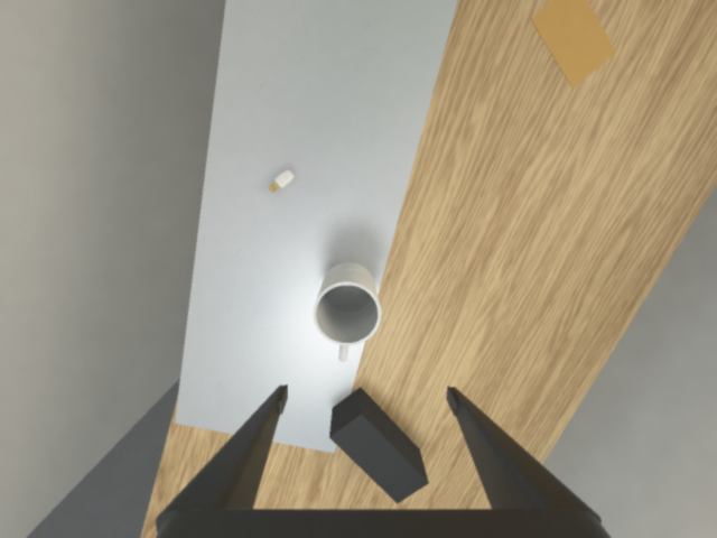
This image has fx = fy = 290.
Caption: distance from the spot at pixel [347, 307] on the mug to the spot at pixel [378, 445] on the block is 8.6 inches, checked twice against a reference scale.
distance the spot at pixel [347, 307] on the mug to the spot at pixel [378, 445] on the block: 8.6 inches.
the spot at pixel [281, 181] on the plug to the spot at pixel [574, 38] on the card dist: 17.2 inches.
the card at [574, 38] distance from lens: 15.4 inches.
